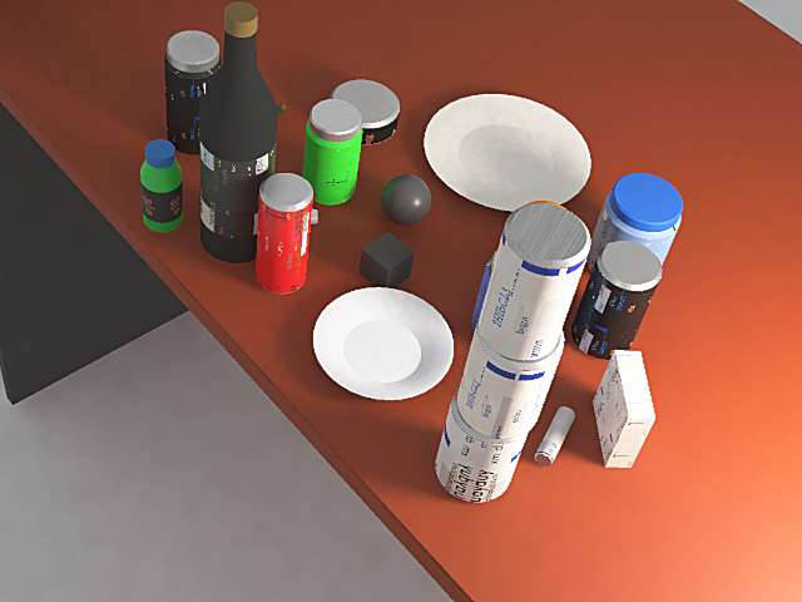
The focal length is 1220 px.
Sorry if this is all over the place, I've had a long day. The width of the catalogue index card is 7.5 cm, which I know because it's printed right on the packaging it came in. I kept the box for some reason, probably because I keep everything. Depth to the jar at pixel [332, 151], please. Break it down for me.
Physical span ~ 6.0 cm
Opposite edges: (304, 149), (359, 154)
Span in pixels = sqrt((359 - 304)**2 + (154 - 149)**2) = 55 px
Depth = focal length * physical span / span in pixels = 1220 * 6.0 / 55 = 133.1 cm
